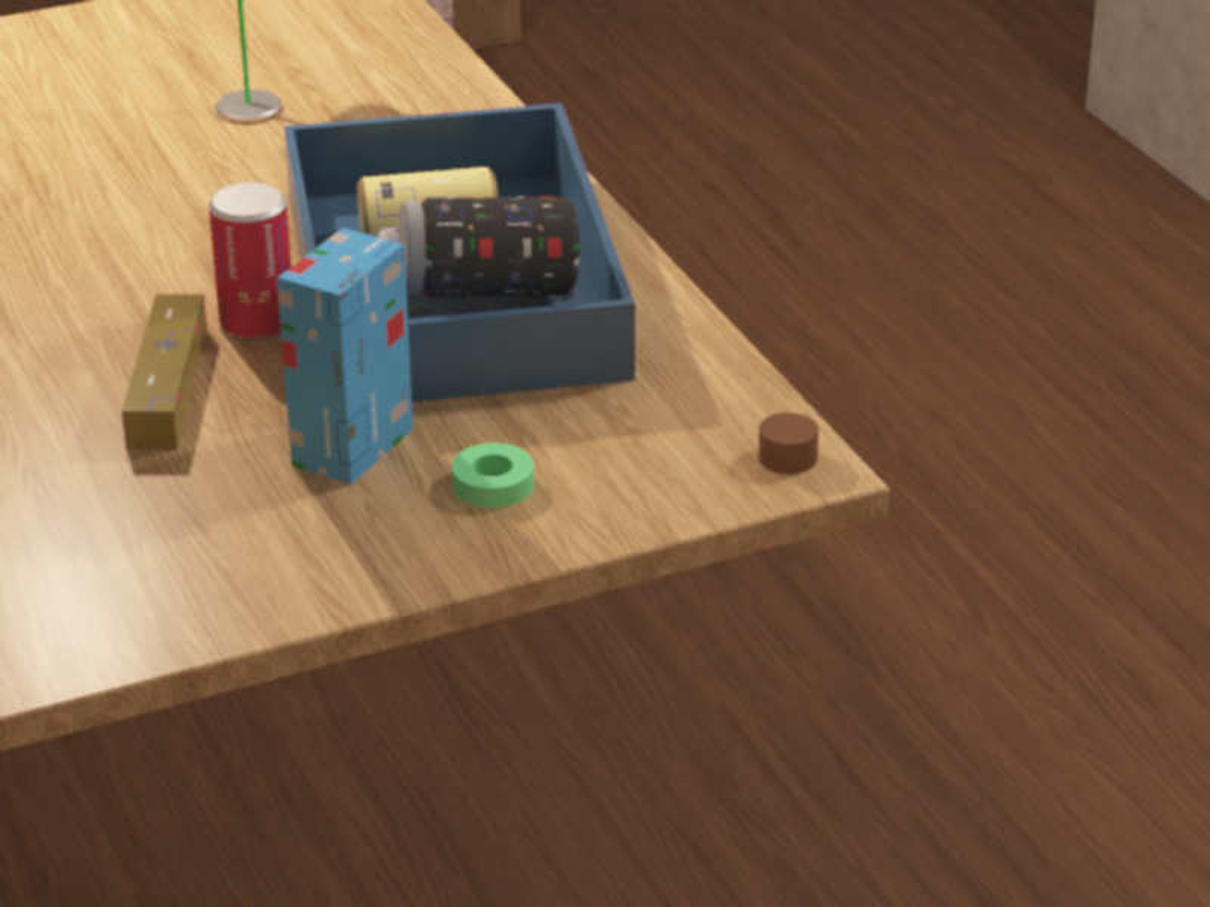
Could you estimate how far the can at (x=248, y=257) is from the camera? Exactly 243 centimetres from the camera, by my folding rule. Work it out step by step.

Distance from the camera: about 243.0 cm (as stated)
There's nothing to calculate: the depth is 243.0 cm.
